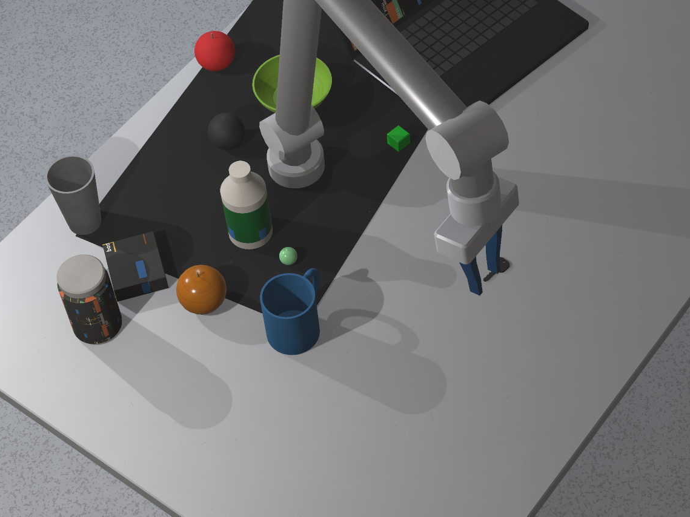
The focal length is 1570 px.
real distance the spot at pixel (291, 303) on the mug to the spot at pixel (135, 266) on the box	0.23 meters.
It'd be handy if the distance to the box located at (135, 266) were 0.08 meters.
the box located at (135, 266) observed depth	2.23 meters.
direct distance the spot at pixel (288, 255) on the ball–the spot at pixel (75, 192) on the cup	0.31 meters.
